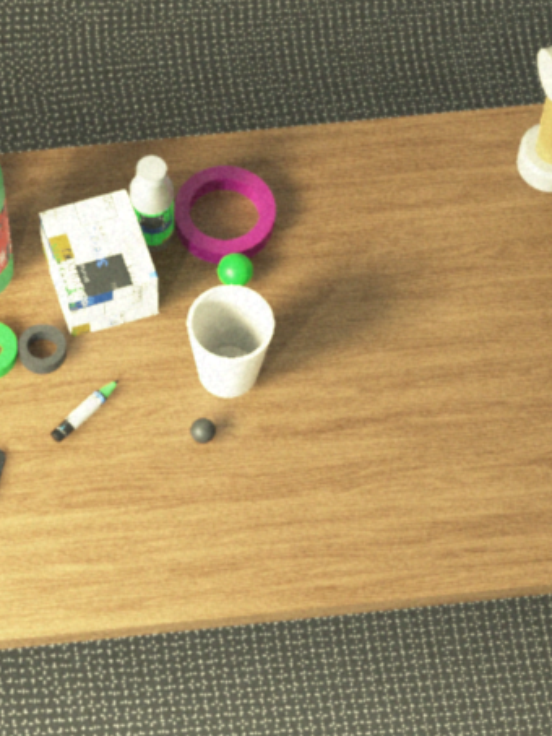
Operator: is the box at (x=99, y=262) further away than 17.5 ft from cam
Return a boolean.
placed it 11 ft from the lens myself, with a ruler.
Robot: false
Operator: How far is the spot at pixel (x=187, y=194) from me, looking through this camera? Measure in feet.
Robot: about 11.5 ft
